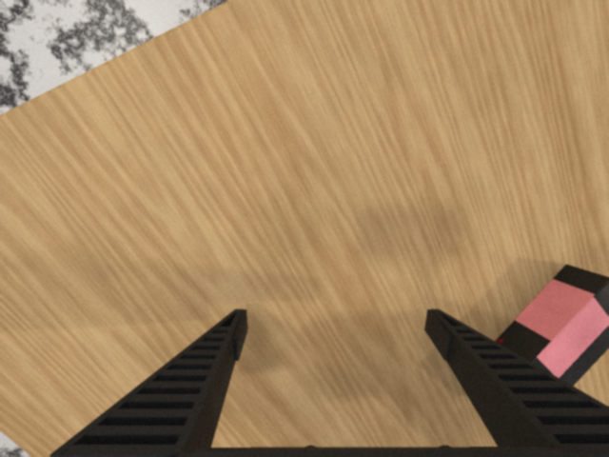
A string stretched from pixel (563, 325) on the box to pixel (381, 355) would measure 12.5 cm.
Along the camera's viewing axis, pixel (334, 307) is 18.3 cm out.
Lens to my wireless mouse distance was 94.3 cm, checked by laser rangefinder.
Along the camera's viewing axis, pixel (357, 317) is 18.8 cm out.
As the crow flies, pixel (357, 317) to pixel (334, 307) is 1.9 cm.
